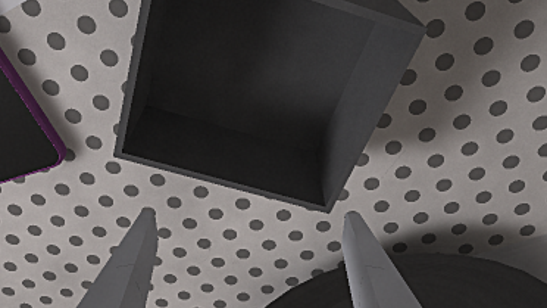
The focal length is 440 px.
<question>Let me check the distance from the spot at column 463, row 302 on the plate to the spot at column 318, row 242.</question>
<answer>11.5 centimetres</answer>
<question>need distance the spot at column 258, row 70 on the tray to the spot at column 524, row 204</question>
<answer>18.2 centimetres</answer>
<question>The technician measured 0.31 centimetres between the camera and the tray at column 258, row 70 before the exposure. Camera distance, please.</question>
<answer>About 22 centimetres, going by the photo. Is 0.31 centimetres a typo?</answer>
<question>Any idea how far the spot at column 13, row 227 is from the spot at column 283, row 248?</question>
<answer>17.5 centimetres</answer>
